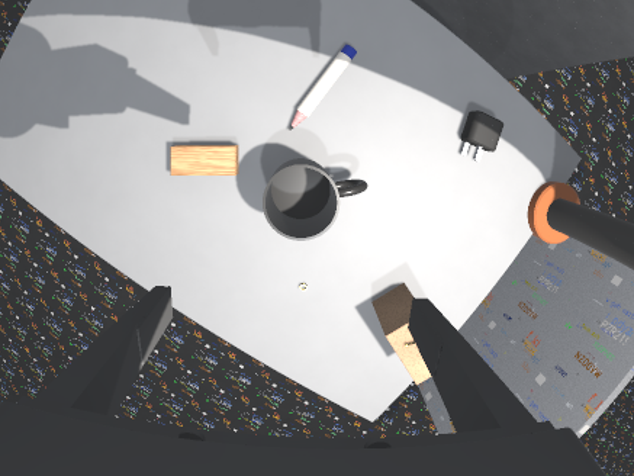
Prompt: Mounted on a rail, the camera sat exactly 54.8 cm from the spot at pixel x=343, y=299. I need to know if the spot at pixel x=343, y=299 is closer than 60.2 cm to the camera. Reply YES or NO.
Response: YES

